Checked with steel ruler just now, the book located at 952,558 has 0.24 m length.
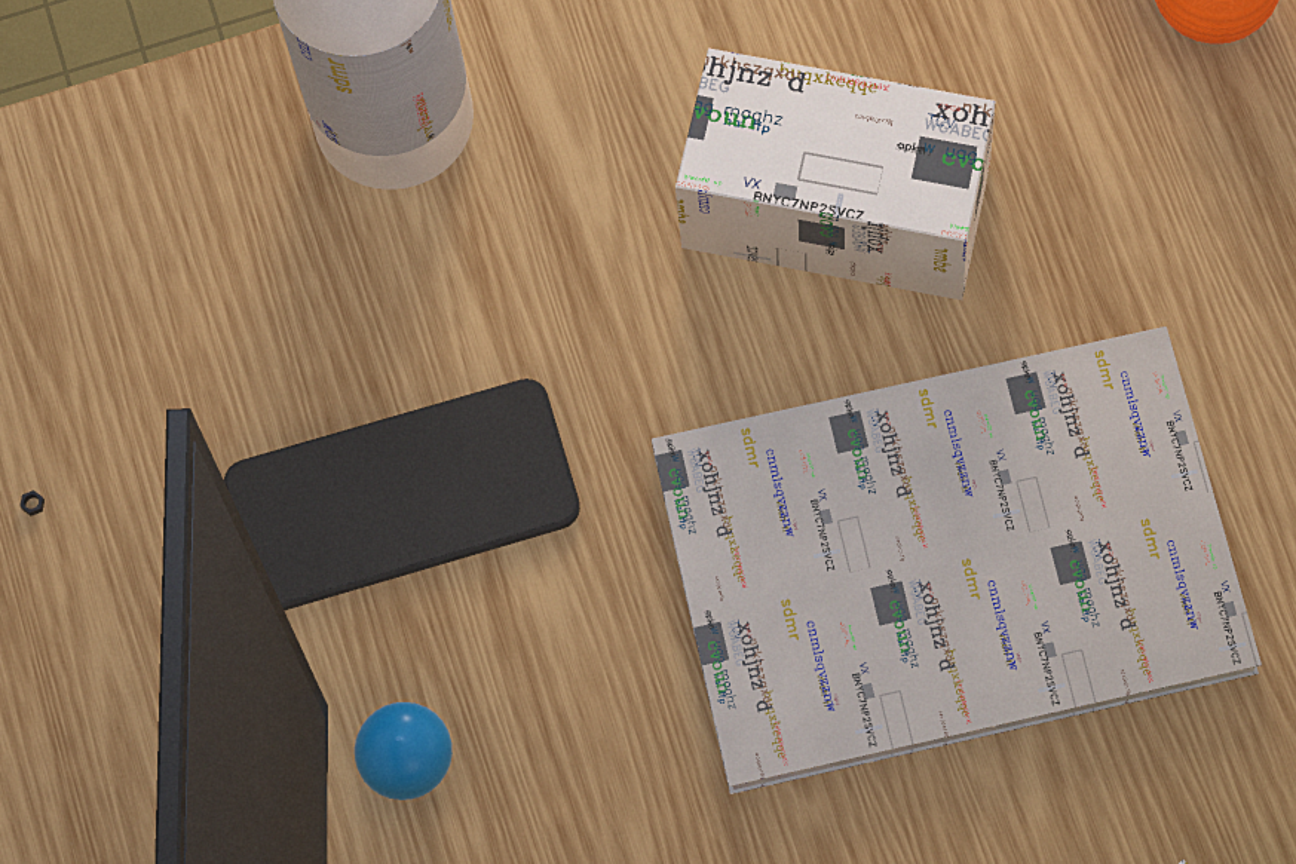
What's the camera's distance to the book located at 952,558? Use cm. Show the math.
Real span = 24.0 cm (your figure)
Endpoints: (691, 616), (1213, 498)
Apparent span = sqrt((1213 - 691)^2 + (616 - 498)^2) = 535 px
Focal length ≈ 3880 px
Depth = focal length * real span / apparent span = 3880 * 24.0 / 535 = 174.1 cm
